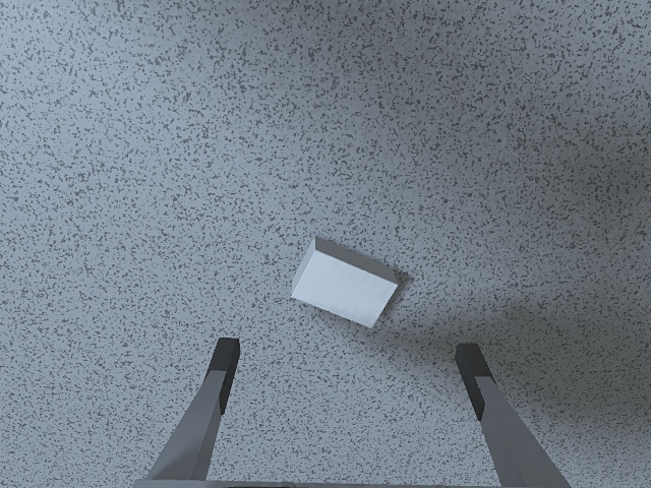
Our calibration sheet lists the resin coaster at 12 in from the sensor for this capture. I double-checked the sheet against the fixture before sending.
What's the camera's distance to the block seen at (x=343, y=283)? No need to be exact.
The block seen at (x=343, y=283) sits about 8 in away.

